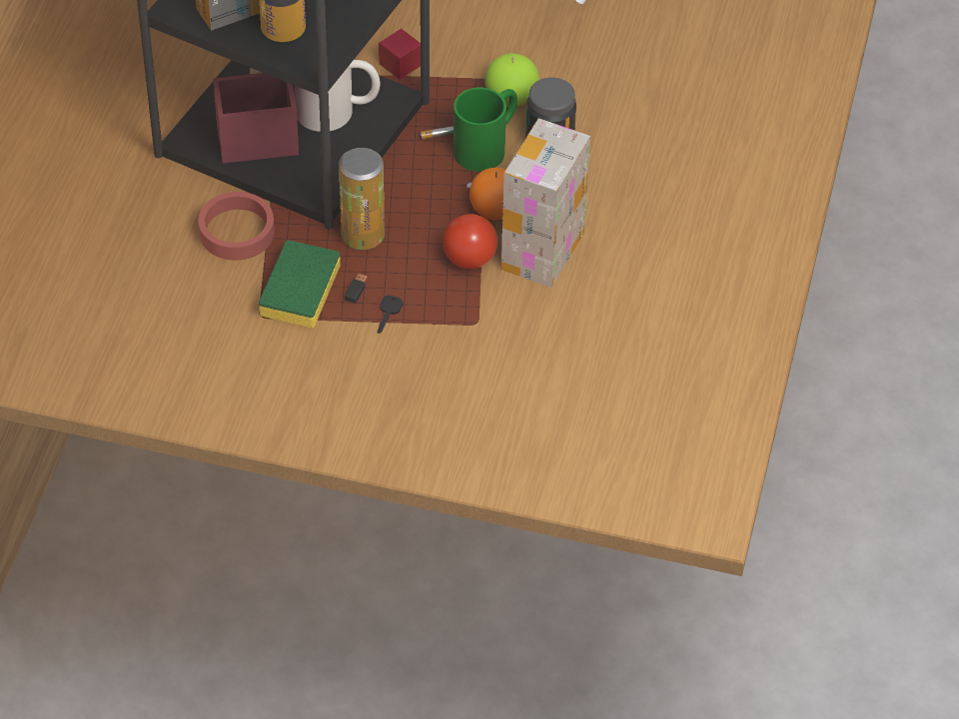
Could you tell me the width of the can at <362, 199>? ~0.05 m
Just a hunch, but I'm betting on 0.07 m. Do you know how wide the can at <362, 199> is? ~0.05 m
